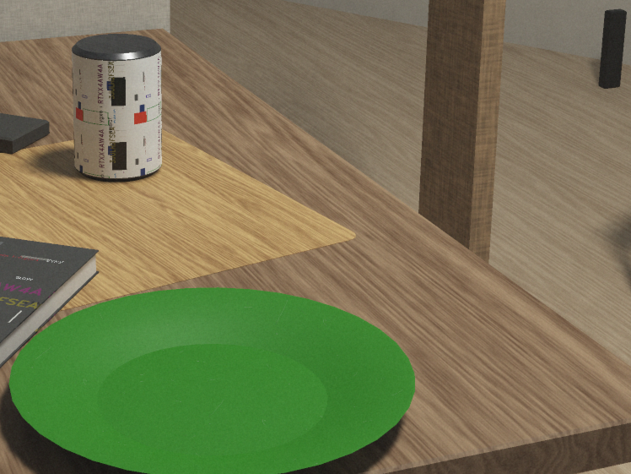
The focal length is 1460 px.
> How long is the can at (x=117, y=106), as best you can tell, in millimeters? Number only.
123
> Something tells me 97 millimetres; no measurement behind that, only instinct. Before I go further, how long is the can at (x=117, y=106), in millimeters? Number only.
123
